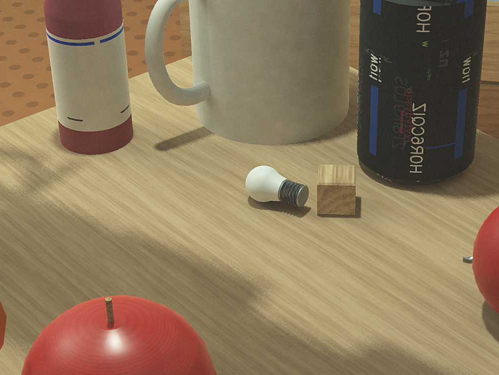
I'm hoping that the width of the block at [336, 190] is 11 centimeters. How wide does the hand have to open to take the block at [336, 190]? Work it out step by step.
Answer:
Depth: about 64.4 cm
Opposite edges: (317, 189), (355, 190)
Size in pixels = sqrt((355 - 317)^2 + (190 - 189)^2) = 38 px
Focal length: about 1260 px
True size = depth * size in pixels / focal length = 64.4 * 38 / 1260 = 1.9 cm
